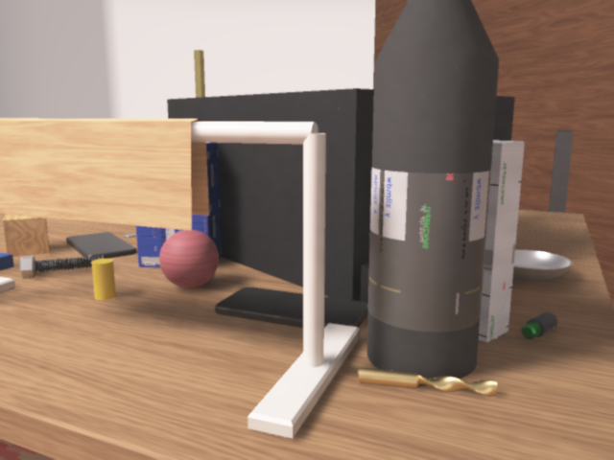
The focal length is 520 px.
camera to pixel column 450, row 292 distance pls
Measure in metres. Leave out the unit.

0.376

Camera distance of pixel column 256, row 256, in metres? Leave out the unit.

0.672

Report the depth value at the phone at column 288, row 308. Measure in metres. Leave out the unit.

0.518

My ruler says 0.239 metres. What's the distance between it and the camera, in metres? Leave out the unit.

0.239

